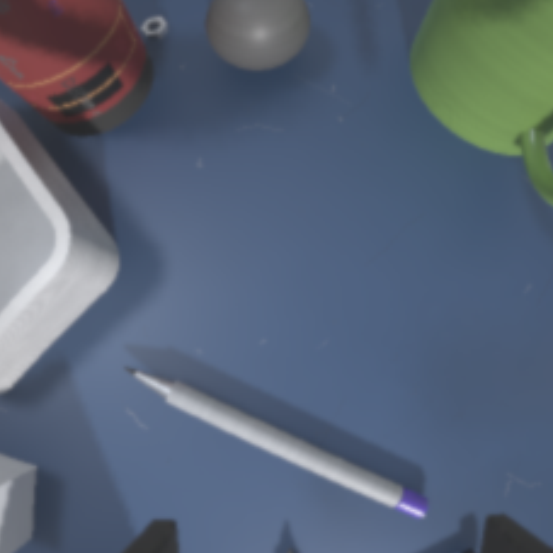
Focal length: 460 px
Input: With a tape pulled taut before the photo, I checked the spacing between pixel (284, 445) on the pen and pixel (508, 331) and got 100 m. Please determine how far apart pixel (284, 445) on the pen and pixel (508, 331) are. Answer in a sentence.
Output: I think there's been a mix-up: it looks like 100 mm, not 100 m.
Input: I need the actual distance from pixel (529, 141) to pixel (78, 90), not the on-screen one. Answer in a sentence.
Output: I get 162 mm.
